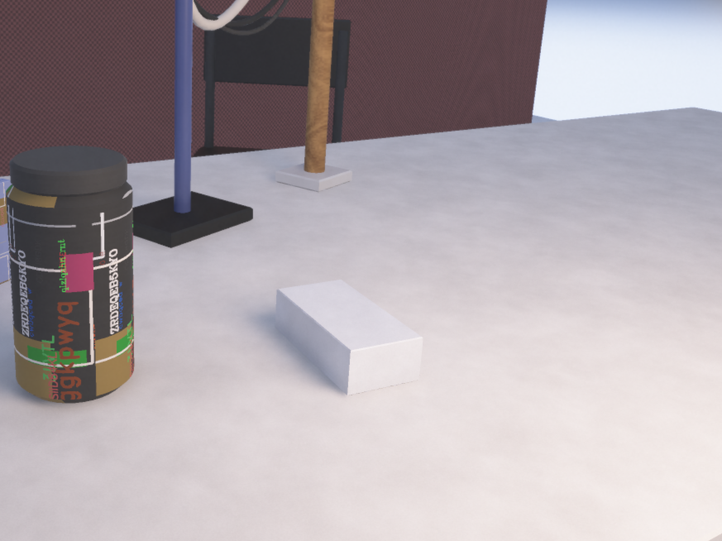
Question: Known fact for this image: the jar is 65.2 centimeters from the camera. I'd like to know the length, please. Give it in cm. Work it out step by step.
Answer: Depth = 65.2 cm (your figure)
Endpoints: (67, 145), (75, 402)
Apparent size = √((75 - 67)² + (402 - 145)²) = 257 px
Focal length ≈ 810 px
Real size = depth · apparent size / focal length = 65.2 · 257 / 810 = 20.7 cm
